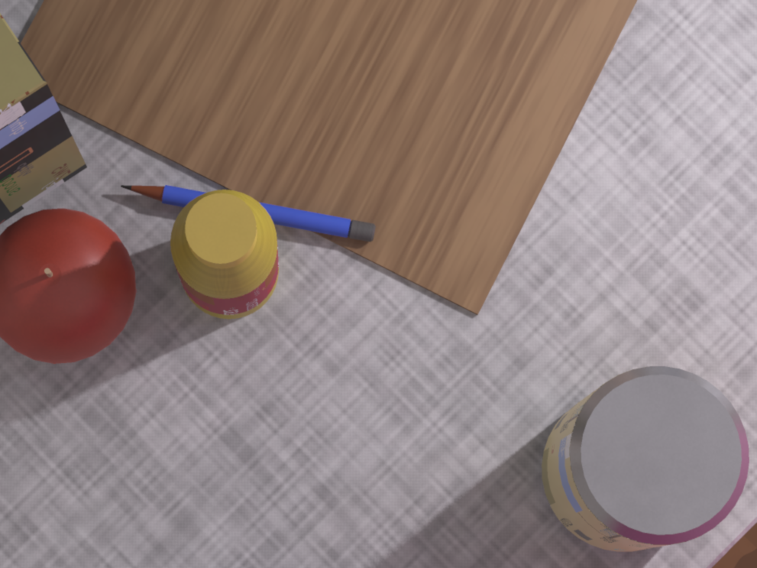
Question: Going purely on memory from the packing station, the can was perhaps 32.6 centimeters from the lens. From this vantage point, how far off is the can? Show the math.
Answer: Physical span: about 7.3 cm
Edge pixels: (628, 370), (660, 546)
Apparent span = sqrt((660 - 628)^2 + (546 - 370)^2) = 179 px
Focal length: about 2090 px
Distance from the camera = focal length * physical span / apparent span = 2090 * 7.3 / 179 = 85.2 cm
